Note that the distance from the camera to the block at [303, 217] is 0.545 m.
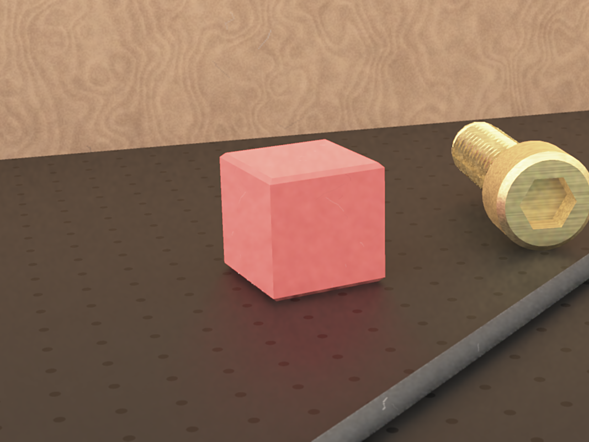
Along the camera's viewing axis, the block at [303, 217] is 0.545 m out.
